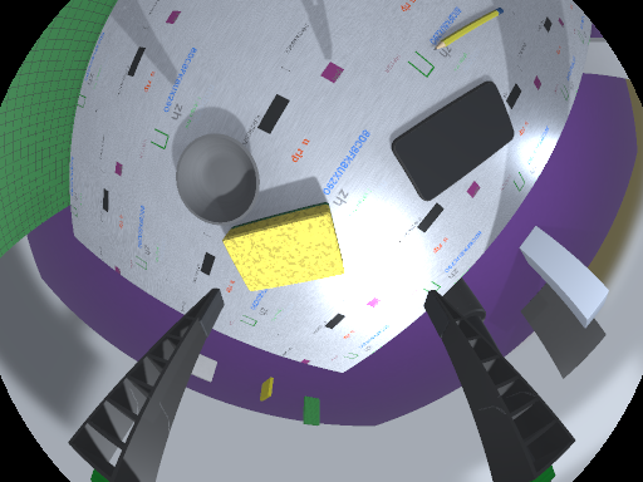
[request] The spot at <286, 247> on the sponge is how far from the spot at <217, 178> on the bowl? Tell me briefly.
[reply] Estimated: 9.9 centimeters.
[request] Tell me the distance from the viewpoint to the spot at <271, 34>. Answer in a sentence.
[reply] It's 12.8 centimeters away.
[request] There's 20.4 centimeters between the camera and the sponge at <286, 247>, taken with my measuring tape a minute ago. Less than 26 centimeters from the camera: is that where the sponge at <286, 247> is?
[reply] Yep.
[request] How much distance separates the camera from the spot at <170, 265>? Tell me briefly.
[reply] Depth: 25.2 centimeters.
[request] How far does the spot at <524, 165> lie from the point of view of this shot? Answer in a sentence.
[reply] It's 18 centimeters away.
